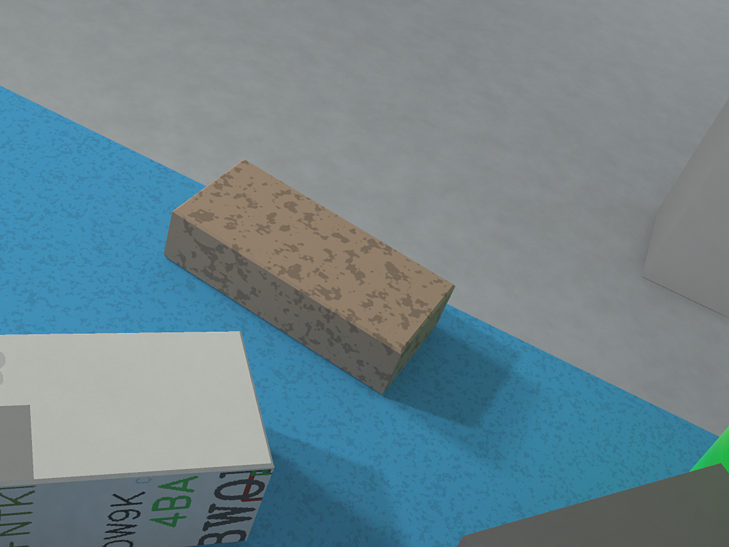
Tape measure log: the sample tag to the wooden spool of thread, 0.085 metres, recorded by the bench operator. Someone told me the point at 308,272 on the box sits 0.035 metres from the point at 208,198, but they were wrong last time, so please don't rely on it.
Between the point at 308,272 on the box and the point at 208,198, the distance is 0.044 metres.
